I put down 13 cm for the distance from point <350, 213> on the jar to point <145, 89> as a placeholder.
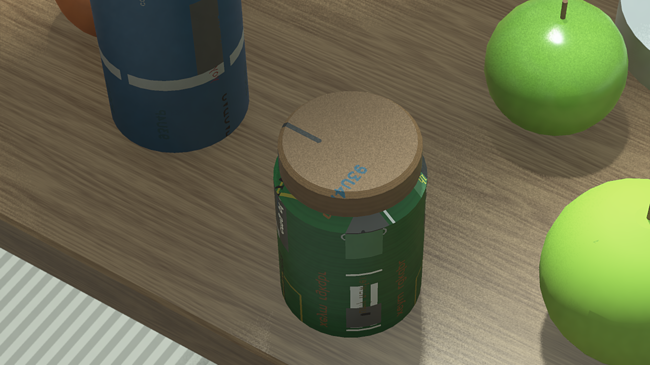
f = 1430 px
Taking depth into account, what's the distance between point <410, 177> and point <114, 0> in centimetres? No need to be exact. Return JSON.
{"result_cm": 16}
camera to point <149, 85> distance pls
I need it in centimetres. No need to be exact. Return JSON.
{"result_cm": 65}
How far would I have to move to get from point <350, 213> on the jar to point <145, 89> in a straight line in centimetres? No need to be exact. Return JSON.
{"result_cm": 15}
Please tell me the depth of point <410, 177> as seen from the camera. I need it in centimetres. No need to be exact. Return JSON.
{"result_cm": 55}
